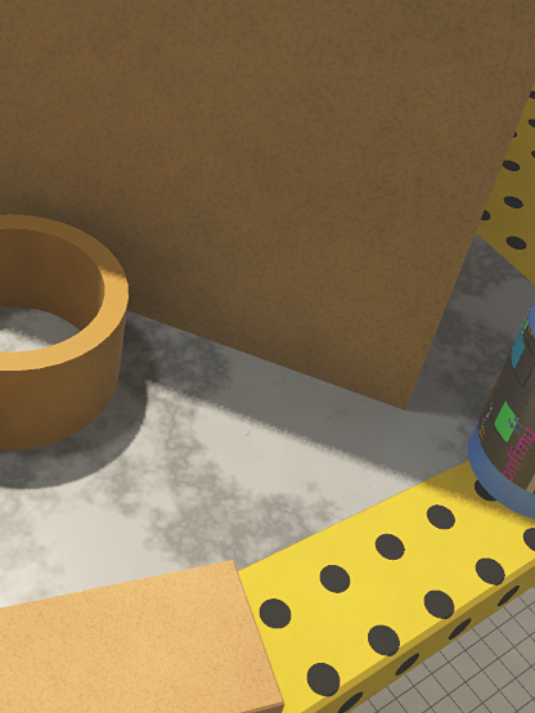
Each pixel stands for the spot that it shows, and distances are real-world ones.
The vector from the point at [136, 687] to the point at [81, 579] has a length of 61 mm.
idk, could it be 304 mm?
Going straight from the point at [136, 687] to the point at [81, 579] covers 61 mm.
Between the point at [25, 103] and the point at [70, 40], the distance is 42 mm.
